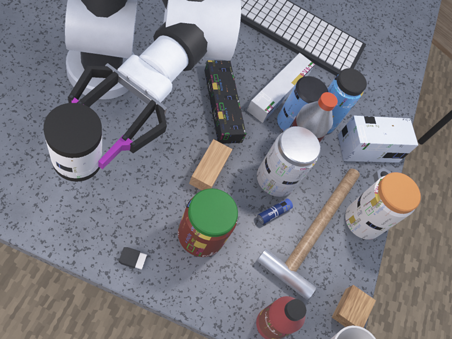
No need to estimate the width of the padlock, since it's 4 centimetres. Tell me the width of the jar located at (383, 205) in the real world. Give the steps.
Distance from the camera ≈ 86.2 cm
Opposite edges: (369, 187), (395, 224)
Apparent size = √((395 - 369)² + (224 - 187)²) = 45 px
Focal length ≈ 490 px
Actual size = distance from the camera · apparent size / focal length = 86.2 · 45 / 490 = 7.9 cm
